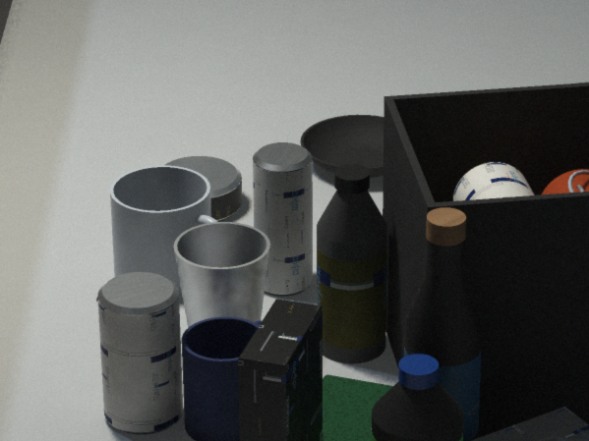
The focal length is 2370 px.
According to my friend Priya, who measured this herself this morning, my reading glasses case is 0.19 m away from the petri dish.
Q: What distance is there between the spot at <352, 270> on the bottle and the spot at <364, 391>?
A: Roughly 0.11 m
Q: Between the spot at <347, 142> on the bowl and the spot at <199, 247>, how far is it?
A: Roughly 0.38 m
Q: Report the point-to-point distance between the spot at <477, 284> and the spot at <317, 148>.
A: Roughly 0.54 m
